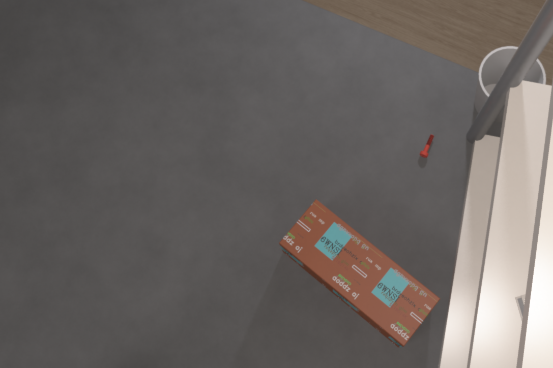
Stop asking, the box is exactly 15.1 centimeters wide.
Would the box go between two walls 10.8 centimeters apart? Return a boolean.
false

